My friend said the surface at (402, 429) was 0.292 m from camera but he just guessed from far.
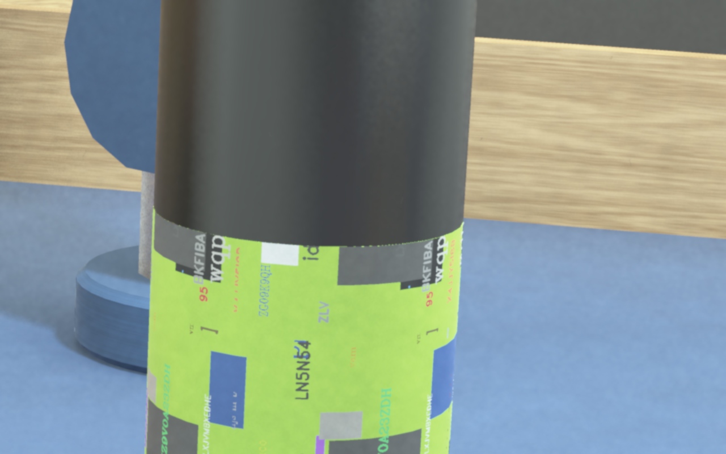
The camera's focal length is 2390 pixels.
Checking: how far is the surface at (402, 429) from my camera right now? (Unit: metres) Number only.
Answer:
0.659
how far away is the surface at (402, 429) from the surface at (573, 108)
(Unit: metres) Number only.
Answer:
0.782
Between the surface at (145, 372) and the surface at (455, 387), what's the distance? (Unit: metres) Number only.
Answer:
0.139
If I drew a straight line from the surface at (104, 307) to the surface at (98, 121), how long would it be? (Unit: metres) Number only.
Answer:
0.084
